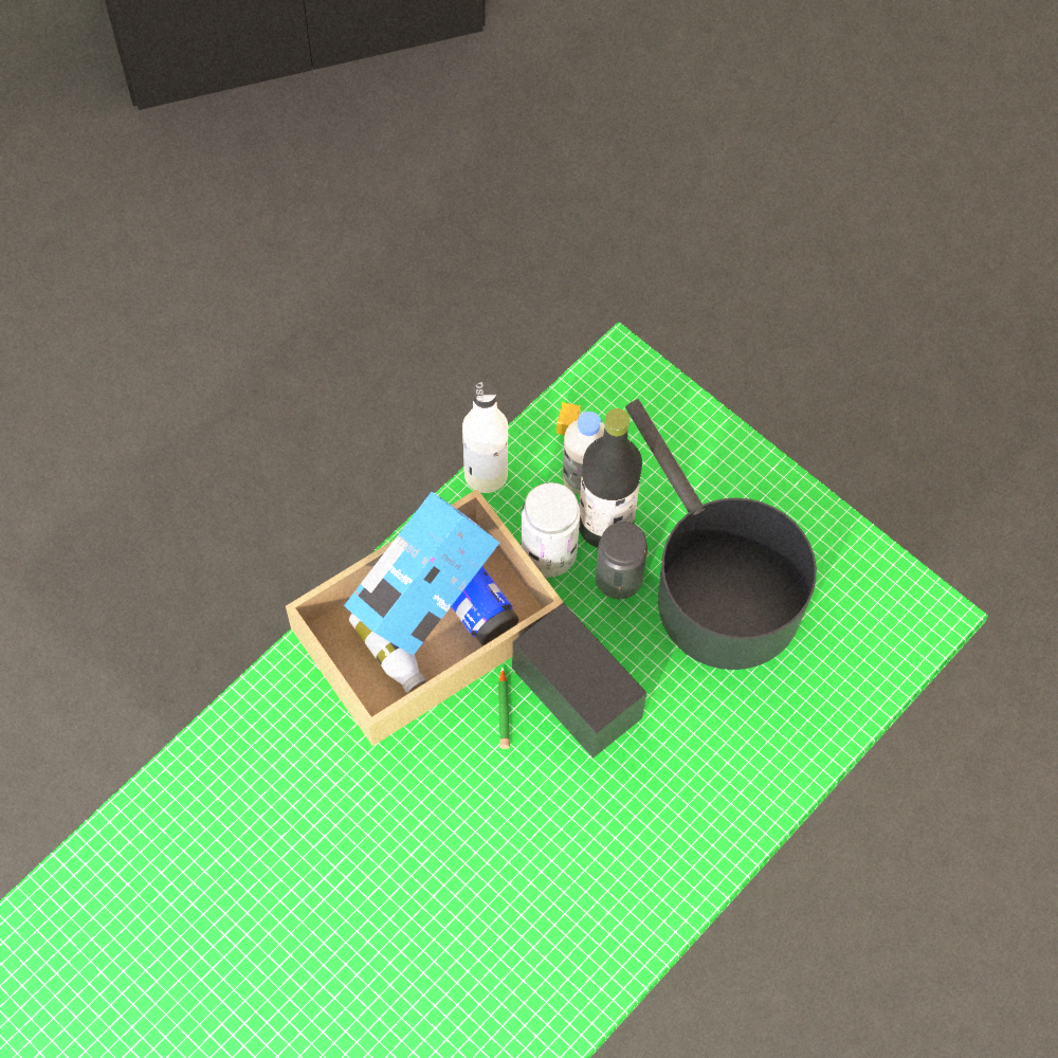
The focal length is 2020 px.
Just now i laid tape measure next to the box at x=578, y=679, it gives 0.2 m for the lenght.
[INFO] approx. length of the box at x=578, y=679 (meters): 0.2
